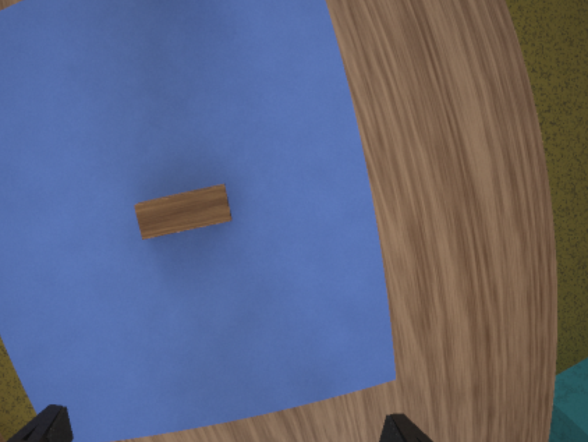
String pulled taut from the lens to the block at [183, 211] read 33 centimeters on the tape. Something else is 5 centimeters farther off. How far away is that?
38 centimeters
